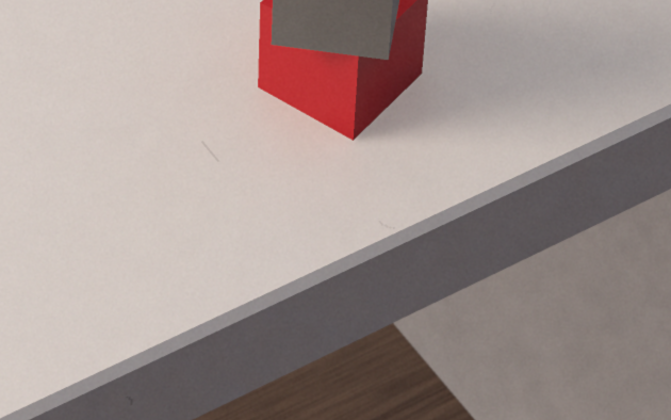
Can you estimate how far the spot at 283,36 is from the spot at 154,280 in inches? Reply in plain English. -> A string stretched from the spot at 154,280 to the spot at 283,36 would measure 2.3 in.
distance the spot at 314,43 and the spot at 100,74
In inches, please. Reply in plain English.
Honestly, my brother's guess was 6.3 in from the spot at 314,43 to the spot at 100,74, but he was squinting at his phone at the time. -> Going straight from the spot at 314,43 to the spot at 100,74 covers 2.3 in.
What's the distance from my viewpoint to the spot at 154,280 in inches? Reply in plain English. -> The camera sees the spot at 154,280 at a depth of 24.4 in.
